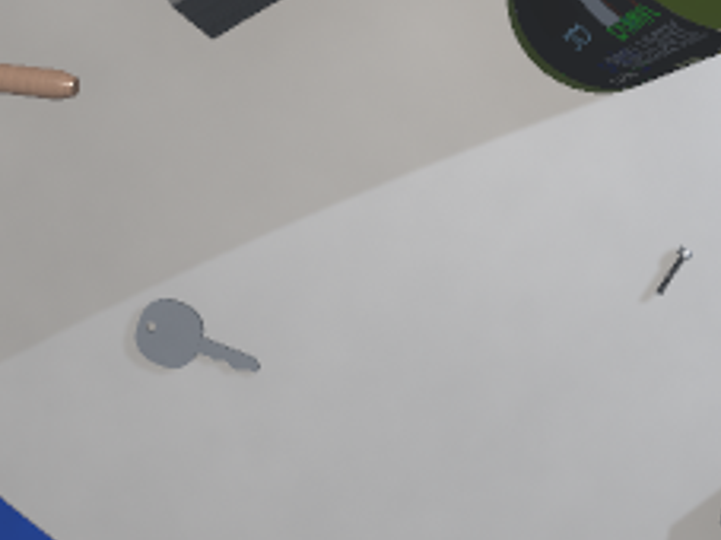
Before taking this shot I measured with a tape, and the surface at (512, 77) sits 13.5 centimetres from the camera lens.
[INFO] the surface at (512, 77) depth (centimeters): 13.5
